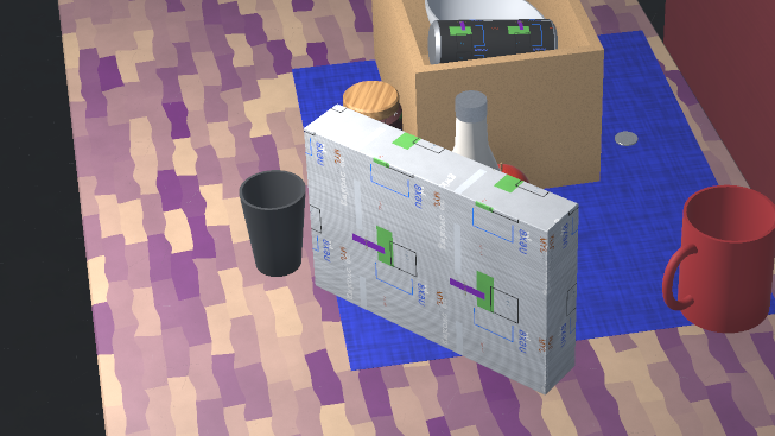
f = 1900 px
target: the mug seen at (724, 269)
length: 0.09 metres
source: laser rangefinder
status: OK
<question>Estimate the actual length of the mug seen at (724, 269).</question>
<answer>The overall length of the mug seen at (724, 269) works out to 0.09 metres.</answer>
